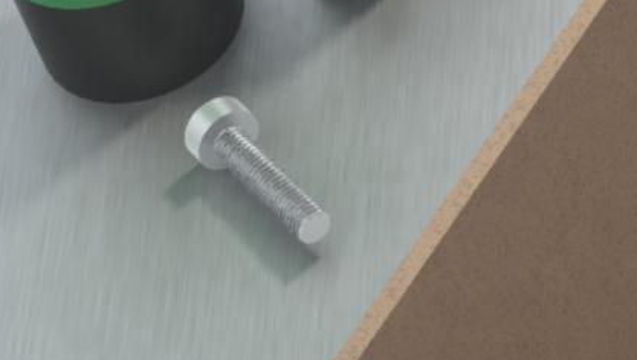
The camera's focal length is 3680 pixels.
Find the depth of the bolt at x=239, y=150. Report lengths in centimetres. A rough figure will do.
Approximately 98cm.

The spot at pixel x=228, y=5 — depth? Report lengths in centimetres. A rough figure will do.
Approximately 102cm.

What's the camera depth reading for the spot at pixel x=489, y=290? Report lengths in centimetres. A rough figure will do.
Approximately 83cm.

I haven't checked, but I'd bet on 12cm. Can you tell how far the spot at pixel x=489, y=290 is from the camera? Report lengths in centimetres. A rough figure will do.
Approximately 83cm.

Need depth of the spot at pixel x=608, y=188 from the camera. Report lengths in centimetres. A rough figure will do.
Approximately 86cm.

